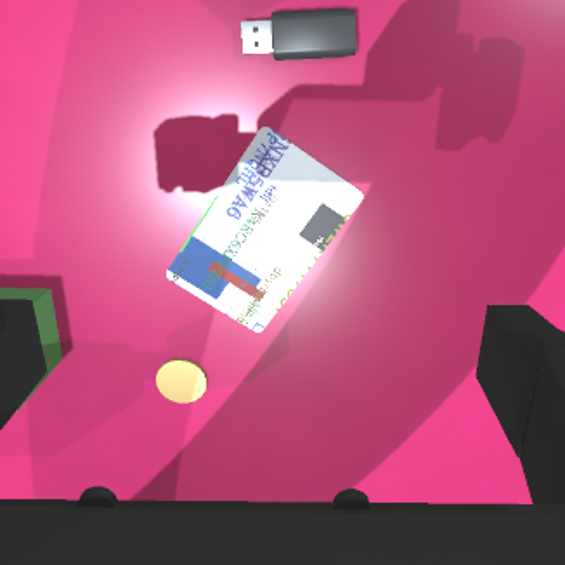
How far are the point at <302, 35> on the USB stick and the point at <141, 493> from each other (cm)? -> Roughly 26 centimeters in a straight line.
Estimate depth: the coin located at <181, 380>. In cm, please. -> Its depth is about 25 centimeters.
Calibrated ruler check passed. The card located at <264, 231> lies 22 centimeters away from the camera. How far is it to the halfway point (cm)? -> Going by the figure you gave, it's 11 centimeters.
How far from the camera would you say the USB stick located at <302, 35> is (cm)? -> 18 centimeters.
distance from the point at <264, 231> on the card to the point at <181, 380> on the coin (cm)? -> I get 9 centimeters.
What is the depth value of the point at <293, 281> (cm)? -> 23 centimeters.
